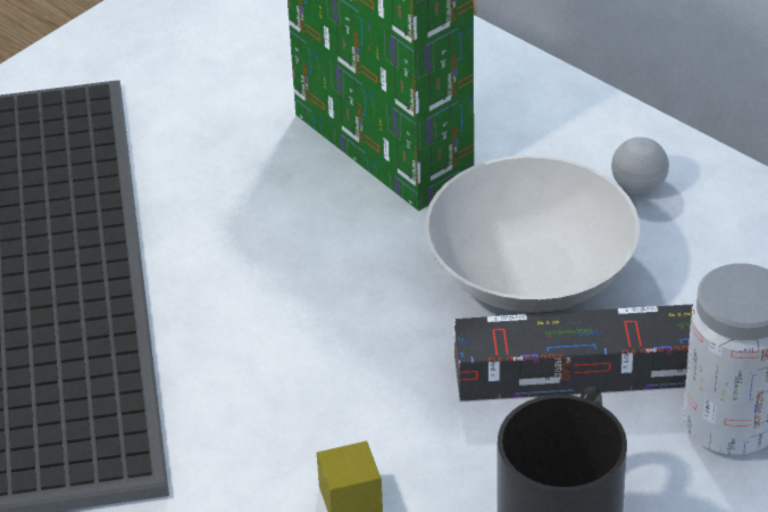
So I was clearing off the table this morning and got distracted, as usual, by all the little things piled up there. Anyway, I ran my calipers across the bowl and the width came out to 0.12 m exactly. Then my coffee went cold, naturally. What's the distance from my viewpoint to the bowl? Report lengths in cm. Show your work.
True span = 12.0 cm, as given
Endpoints: (425, 233), (639, 233)
Span in the image = 639 - 425 = 214 px
Focal length ≈ 2230 px
Depth = focal length · true span / span in the image = 2230 · 12.0 / 214 = 125.0 cm
